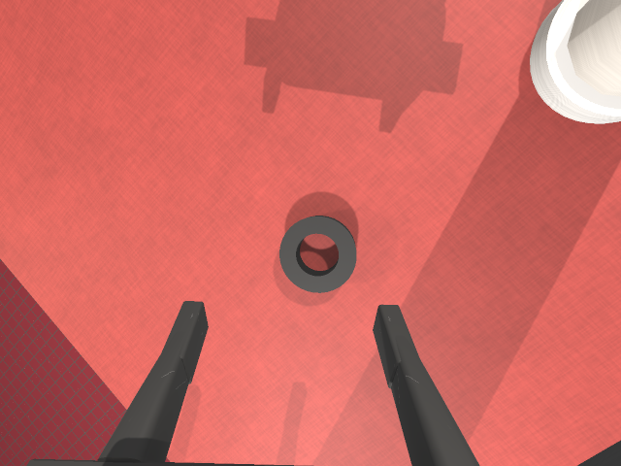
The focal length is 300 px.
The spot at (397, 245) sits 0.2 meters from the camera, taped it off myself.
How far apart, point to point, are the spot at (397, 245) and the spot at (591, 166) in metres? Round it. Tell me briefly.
0.11 meters

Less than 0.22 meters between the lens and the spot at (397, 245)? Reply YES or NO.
YES

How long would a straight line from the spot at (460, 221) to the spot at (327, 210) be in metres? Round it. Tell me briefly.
Straight line: 0.08 meters.

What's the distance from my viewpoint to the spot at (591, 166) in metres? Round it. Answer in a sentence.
It's 0.18 meters away.

